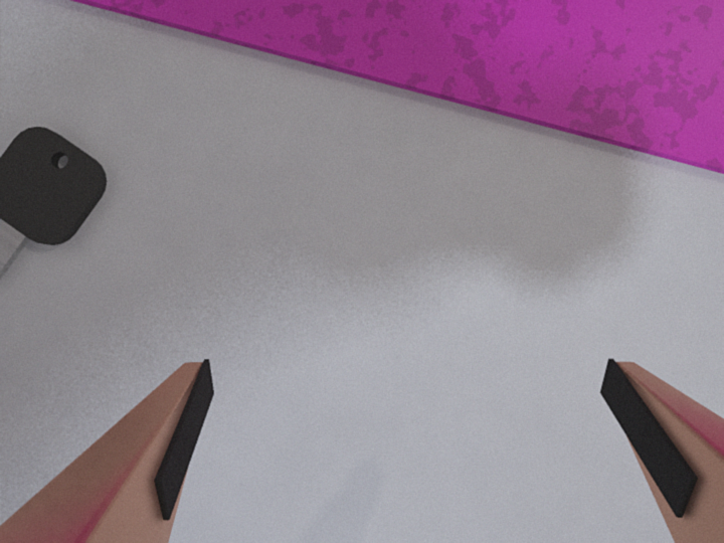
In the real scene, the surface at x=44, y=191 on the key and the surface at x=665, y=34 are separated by 6 in, point to point.
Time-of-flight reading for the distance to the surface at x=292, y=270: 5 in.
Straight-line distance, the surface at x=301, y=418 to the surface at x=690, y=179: 4 in.
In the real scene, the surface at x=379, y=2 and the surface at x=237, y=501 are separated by 5 in, point to point.
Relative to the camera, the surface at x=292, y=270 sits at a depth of 5 in.
